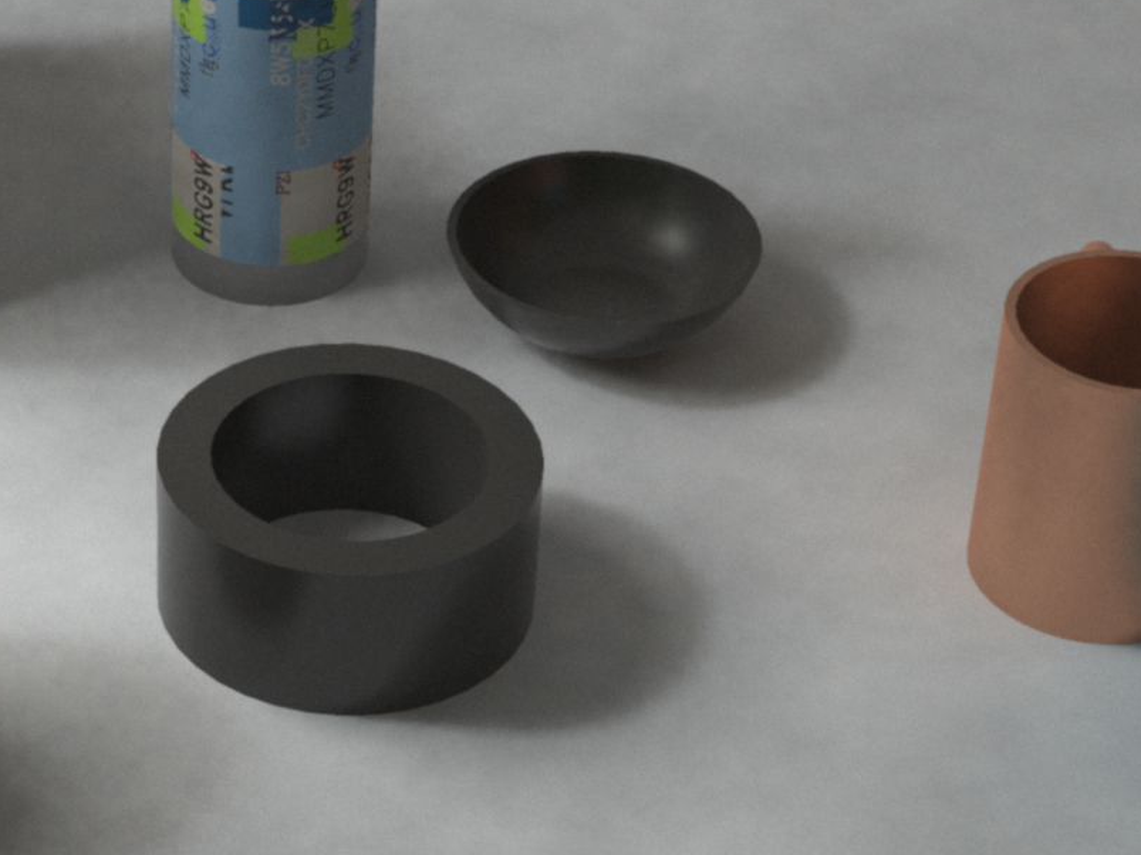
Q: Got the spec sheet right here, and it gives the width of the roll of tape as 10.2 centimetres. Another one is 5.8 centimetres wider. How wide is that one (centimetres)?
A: 16 centimetres.
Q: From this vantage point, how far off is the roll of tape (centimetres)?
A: Roughly 105.2 centimetres.
